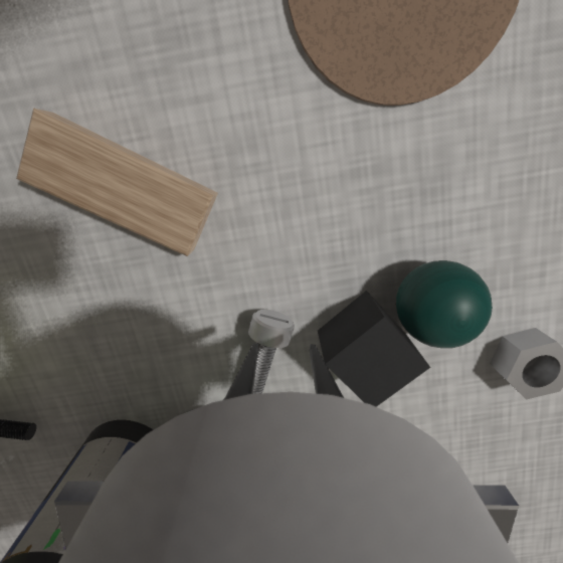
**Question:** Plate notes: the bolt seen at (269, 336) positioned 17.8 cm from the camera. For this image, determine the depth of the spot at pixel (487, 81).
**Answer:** ~16.3 cm

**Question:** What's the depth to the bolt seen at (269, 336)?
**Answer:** 17.8 cm

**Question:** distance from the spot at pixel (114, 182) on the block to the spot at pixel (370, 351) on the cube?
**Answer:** ~14 cm

